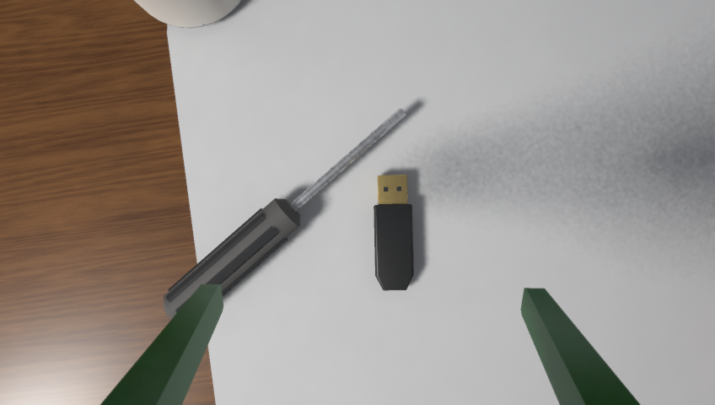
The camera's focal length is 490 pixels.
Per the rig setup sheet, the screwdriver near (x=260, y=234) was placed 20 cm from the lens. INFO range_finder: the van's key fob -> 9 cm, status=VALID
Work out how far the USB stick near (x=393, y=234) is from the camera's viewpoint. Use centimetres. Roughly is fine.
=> 21 cm
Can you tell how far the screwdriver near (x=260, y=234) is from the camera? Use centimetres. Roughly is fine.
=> 20 cm
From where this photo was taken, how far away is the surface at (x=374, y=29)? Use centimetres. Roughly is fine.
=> 22 cm
